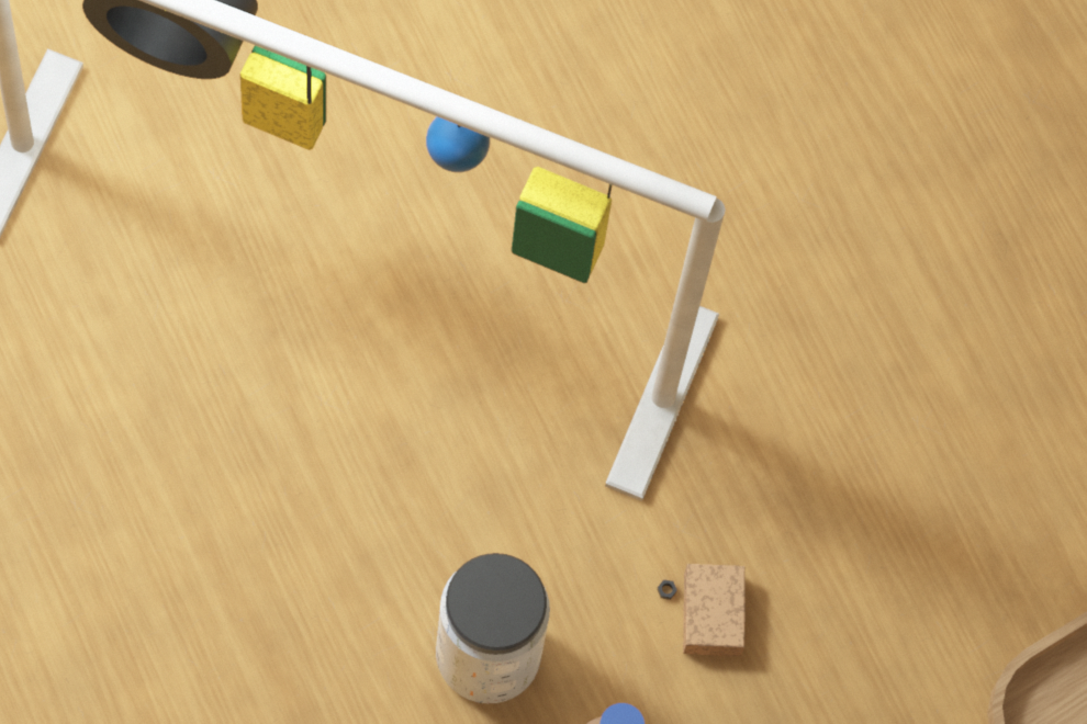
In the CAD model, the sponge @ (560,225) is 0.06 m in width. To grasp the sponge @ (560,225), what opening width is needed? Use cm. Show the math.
Physical span = 6.0 cm (your figure)
So the width is 6.0 cm.
